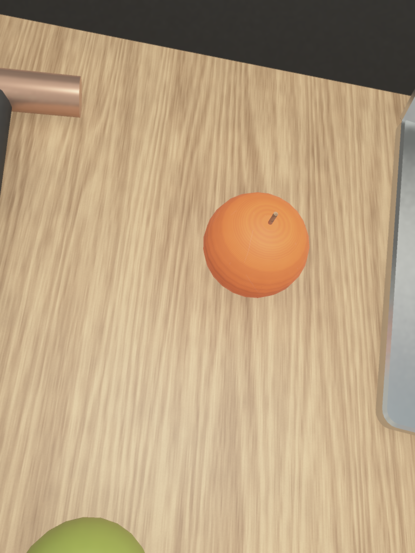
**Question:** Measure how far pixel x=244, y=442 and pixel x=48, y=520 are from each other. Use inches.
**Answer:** 4.3

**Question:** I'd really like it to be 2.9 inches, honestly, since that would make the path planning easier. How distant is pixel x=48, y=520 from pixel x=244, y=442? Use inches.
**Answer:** 4.3

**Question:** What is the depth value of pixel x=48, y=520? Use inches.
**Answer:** 10

